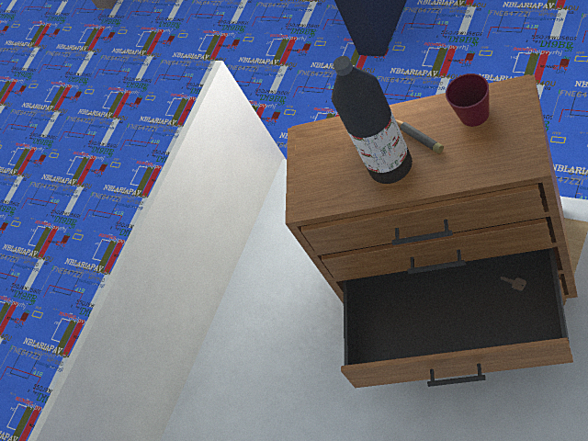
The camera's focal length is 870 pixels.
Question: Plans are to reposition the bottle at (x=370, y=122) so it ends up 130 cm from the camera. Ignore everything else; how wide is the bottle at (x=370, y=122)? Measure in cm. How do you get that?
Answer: Distance from the camera ~ 155.6 cm
Edge pixels: (346, 130), (390, 108)
Size in pixels = sqrt((390 - 346)**2 + (130 - 108)**2) = 49 px
True size = distance from the camera * size in pixels / focal length = 155.6 * 49 / 870 = 8.8 cm
